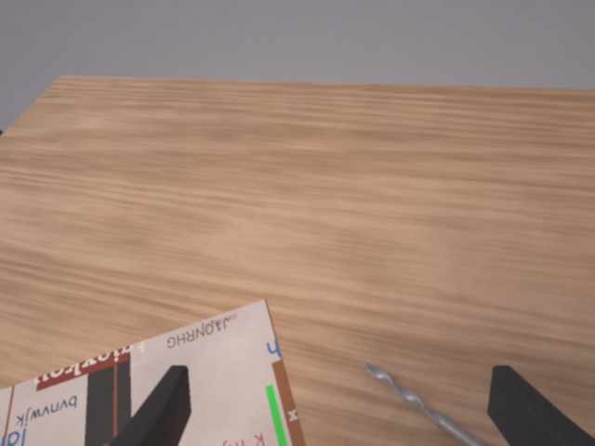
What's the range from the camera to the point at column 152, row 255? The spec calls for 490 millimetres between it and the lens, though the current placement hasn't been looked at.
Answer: Around 250 millimetres.
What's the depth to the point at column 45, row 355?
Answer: It's about 219 millimetres away.
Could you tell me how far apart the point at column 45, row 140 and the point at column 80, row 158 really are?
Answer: It's about 56 millimetres.
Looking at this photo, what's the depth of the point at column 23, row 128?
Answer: Roughly 363 millimetres from the viewpoint.
